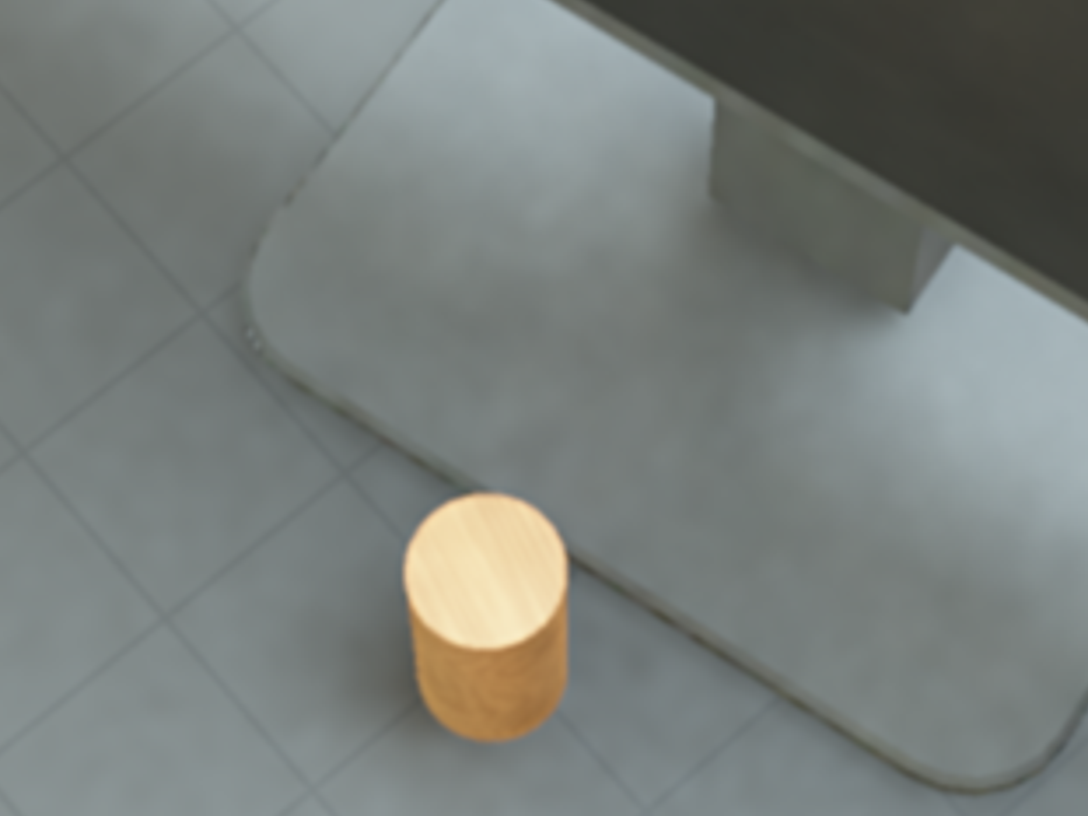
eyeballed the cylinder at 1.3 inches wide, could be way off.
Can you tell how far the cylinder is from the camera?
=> around 33.4 inches
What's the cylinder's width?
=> around 1.2 inches
